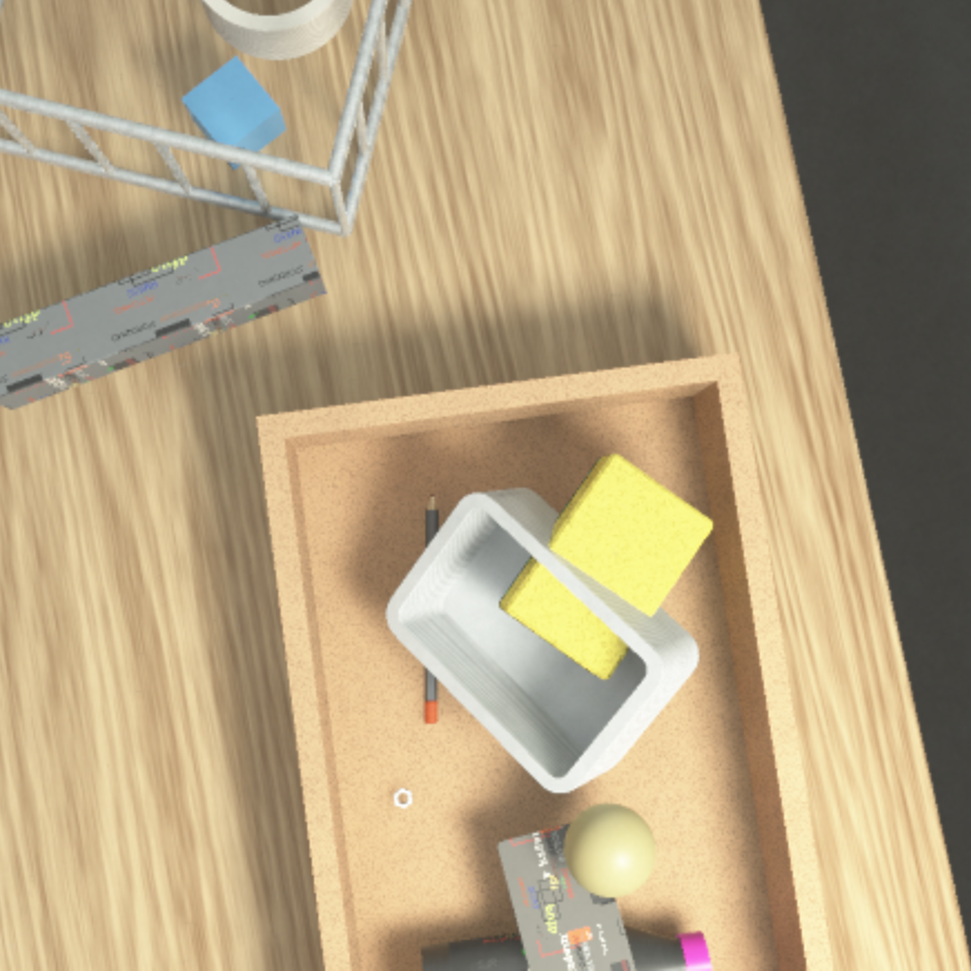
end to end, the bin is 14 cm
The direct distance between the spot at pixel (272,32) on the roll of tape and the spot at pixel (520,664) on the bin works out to 36.6 cm.
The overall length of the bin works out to 14 cm.
